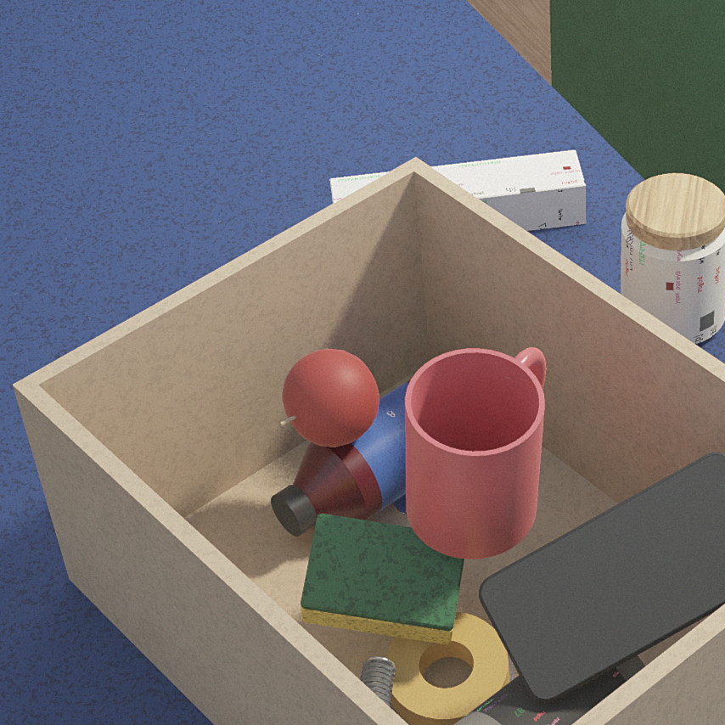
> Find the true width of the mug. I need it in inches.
Close to 3 inches.
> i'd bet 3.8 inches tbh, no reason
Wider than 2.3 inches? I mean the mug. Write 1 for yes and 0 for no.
1
